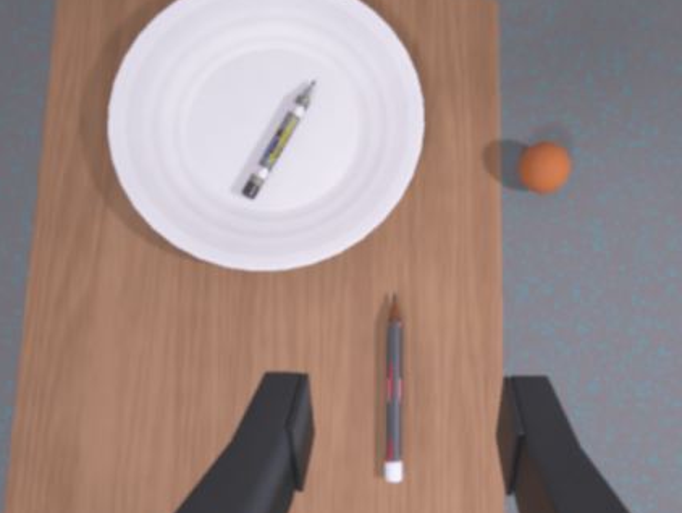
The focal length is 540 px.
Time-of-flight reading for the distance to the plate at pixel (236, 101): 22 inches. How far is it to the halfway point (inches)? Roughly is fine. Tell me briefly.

That would be 11 inches.

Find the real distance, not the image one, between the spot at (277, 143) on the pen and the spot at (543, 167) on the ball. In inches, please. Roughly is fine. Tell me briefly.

Straight line: 10 inches.

